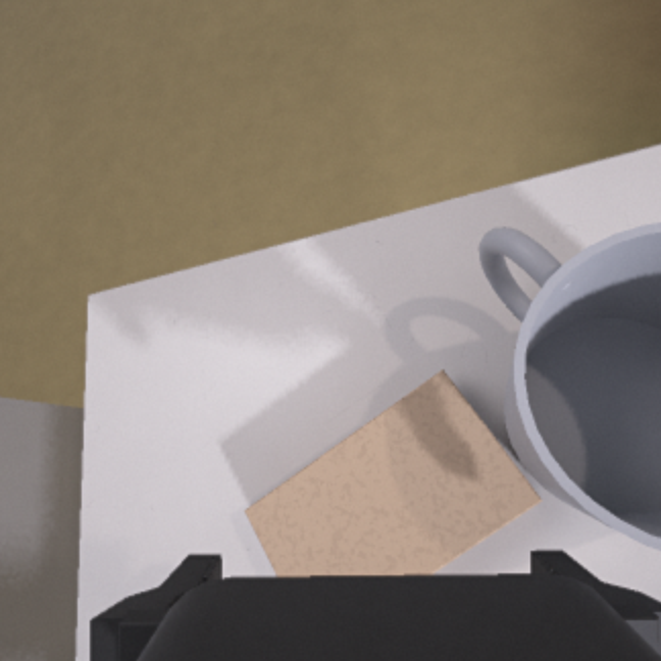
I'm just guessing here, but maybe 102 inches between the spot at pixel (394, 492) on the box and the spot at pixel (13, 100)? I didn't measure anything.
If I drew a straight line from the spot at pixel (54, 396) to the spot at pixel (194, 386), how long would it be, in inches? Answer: 50 inches
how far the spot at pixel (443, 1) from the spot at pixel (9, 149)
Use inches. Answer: 59 inches
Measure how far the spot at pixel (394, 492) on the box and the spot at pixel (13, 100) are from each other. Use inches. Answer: 84 inches
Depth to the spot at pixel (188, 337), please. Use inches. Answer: 11 inches
